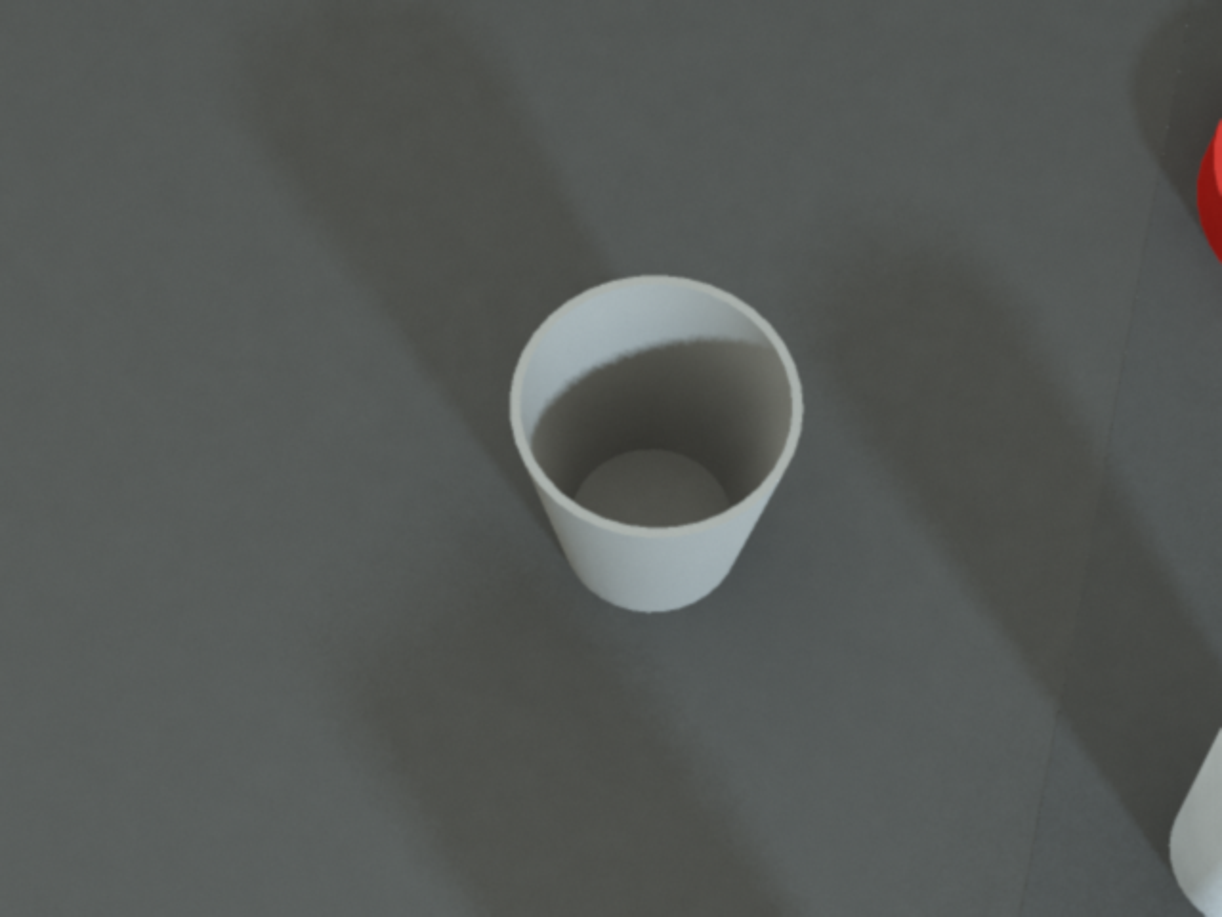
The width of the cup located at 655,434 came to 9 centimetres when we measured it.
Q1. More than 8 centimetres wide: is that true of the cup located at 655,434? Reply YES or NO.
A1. YES

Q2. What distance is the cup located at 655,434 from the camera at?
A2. Depth: 74 centimetres.

